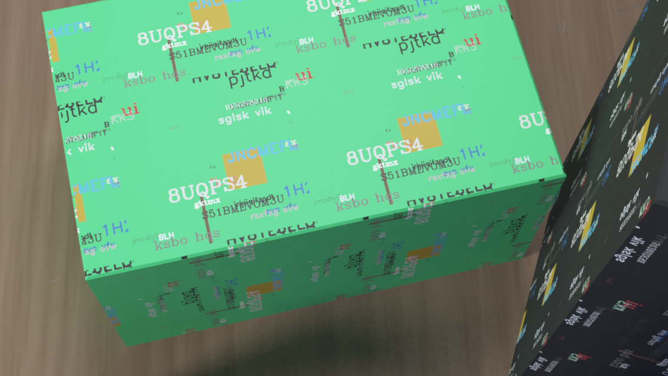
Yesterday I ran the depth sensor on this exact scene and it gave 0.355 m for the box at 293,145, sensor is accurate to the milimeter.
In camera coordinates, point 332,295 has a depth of 0.414 m.
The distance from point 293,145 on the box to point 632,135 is 0.114 m.
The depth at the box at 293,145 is 0.355 m.
